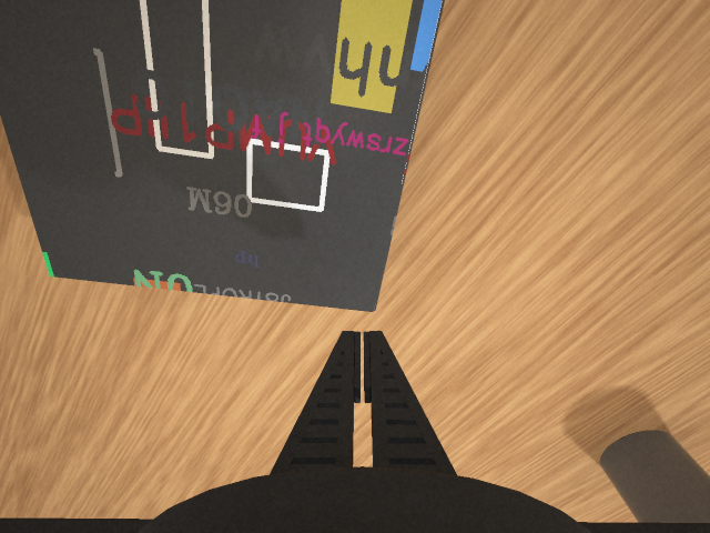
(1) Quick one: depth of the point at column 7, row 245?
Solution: 14.5 cm.
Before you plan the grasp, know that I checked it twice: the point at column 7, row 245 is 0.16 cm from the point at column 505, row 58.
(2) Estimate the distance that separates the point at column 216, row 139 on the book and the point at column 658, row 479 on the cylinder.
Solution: 28.4 cm.
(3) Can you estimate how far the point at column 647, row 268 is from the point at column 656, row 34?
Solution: 9.7 cm.
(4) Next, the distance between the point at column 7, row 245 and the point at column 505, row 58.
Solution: Roughly 21.1 cm. The 0.16 cm figure must have the wrong number or unit.
